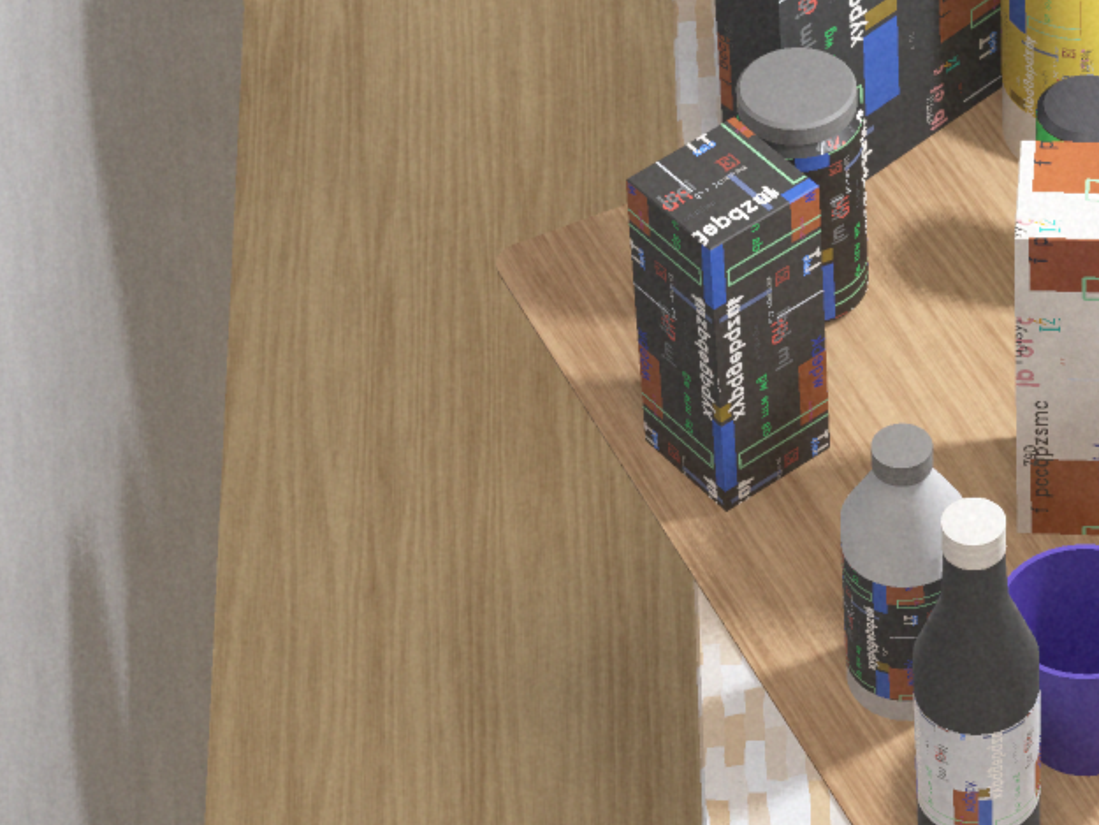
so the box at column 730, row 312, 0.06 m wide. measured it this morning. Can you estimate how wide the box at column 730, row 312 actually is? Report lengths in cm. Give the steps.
Actual span = 6.0 cm (as stated)
Answer: 6.0 cm
